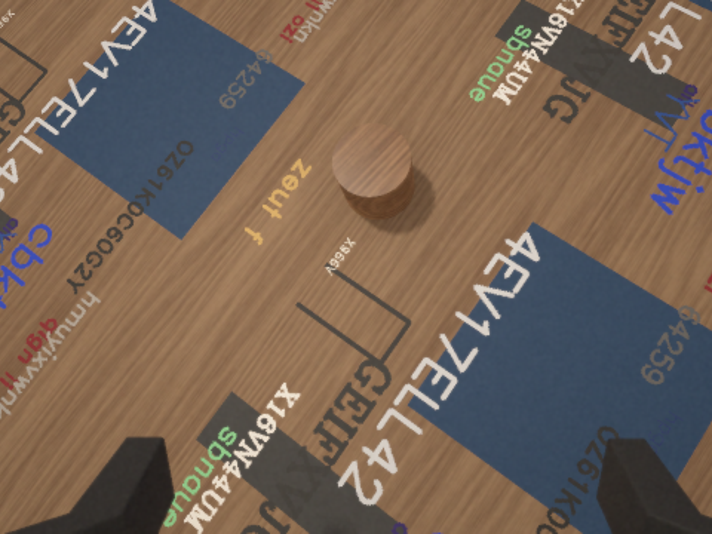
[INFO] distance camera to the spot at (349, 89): 0.262 meters
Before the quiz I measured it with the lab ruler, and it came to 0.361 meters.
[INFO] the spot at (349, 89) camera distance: 0.361 meters
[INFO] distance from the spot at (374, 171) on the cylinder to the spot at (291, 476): 0.171 meters
